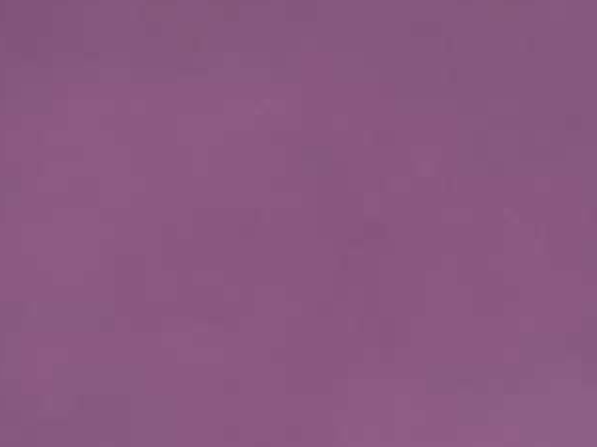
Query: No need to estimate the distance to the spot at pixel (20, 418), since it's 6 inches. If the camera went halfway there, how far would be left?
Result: 3 inches.
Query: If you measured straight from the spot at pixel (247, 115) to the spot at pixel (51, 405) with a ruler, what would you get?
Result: 2 inches.
